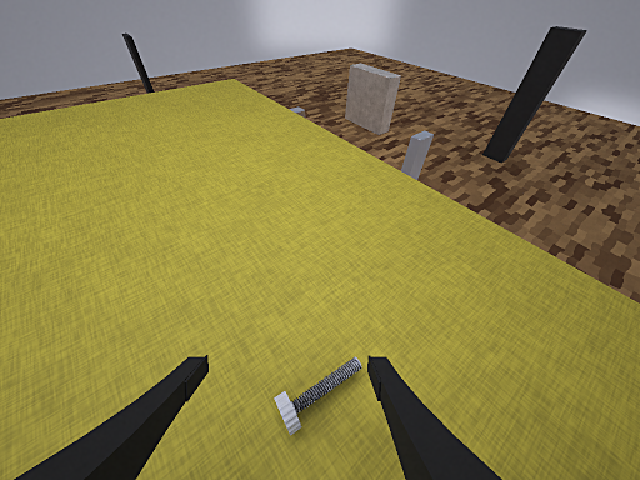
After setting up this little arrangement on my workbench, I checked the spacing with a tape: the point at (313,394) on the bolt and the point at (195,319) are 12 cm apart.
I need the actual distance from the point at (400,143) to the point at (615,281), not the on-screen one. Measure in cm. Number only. 210.8
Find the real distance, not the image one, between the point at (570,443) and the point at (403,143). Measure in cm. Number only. 308.9
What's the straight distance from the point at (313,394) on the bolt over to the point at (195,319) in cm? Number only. 12
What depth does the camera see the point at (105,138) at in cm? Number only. 43.8
